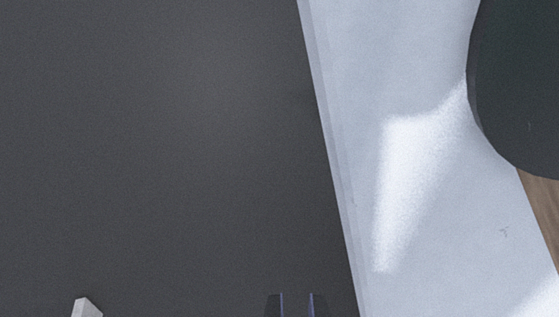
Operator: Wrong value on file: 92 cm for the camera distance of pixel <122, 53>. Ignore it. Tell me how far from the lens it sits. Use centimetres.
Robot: 86.4 cm
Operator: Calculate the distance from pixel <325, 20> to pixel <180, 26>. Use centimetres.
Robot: 83 cm
